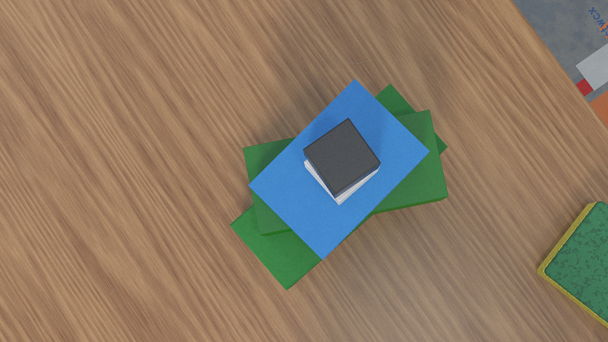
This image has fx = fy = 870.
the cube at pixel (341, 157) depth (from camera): 0.45 m.
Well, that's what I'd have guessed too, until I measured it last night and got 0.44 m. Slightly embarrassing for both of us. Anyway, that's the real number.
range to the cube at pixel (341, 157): 0.44 m.
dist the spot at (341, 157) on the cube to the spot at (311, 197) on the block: 0.06 m.
